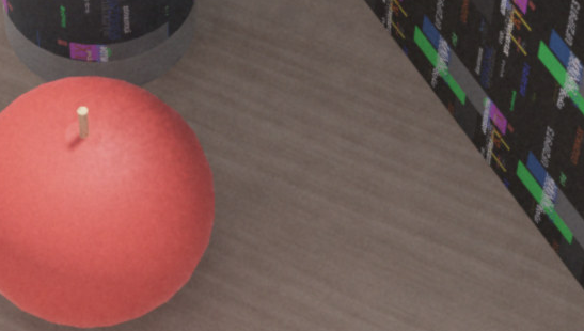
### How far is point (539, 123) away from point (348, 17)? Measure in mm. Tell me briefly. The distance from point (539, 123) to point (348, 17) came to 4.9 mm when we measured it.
About 92 mm, going by the photo. Is 4.9 mm a typo?

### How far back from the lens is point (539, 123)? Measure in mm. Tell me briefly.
It's 641 mm away.

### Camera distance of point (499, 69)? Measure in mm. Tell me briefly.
The depth is 650 mm.

